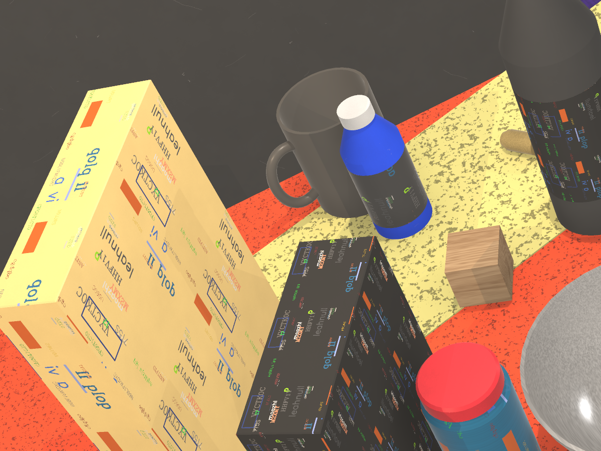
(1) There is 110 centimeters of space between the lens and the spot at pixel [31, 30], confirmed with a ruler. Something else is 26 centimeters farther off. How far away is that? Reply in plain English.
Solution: That would be 136 centimeters.
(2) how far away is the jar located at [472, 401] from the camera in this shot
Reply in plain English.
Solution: 61.9 centimeters from the camera.
